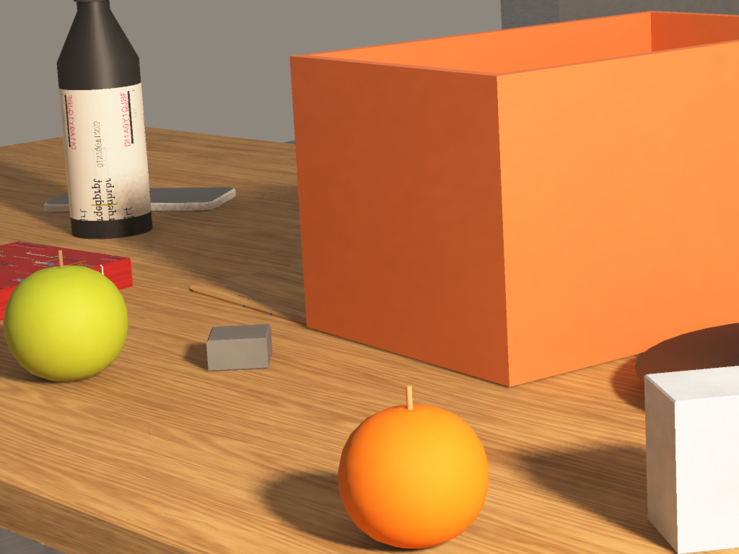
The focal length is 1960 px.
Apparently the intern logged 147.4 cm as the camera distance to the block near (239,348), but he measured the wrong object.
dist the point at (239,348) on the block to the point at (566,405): 20.9 cm
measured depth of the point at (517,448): 96.6 cm
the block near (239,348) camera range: 113.7 cm
